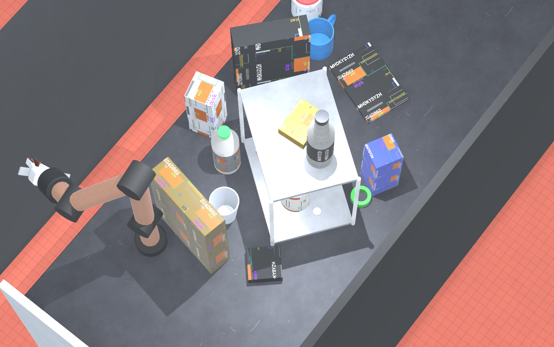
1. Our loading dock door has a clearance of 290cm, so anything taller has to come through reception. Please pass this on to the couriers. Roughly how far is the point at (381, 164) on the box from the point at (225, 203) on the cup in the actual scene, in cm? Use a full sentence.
The direct distance between the point at (381, 164) on the box and the point at (225, 203) on the cup works out to 41 cm.
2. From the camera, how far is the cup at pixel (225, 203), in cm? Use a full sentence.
The z-distance from the camera to the cup at pixel (225, 203) is 354 cm.
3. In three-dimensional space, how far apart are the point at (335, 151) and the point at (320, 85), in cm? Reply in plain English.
Straight-line distance, the point at (335, 151) to the point at (320, 85): 17 cm.
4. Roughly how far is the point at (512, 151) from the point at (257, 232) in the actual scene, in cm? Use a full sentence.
A straight line from the point at (512, 151) to the point at (257, 232) would be 68 cm long.
